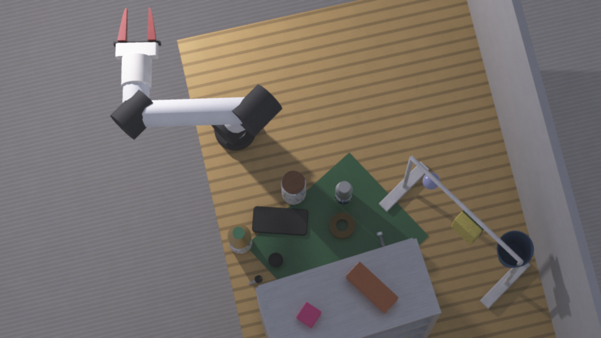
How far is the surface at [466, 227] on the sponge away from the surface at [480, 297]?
35 centimeters.
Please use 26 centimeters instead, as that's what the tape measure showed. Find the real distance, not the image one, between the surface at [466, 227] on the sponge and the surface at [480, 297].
26 centimeters.
